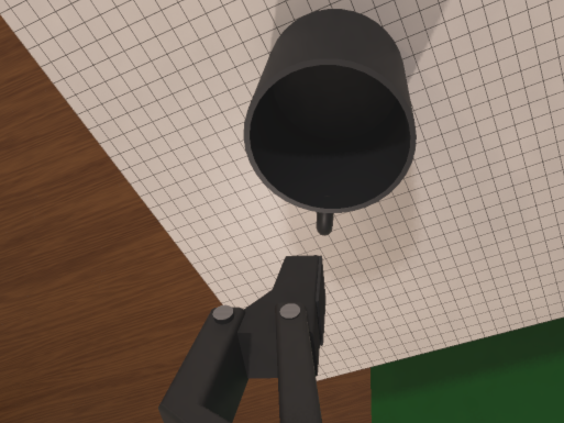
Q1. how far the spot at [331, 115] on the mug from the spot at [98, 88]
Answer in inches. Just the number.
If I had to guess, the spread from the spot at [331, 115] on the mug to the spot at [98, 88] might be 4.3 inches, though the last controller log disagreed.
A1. 5.9

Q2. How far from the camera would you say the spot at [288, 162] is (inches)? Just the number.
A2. 12.5

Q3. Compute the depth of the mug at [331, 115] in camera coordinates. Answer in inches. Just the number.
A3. 13.7

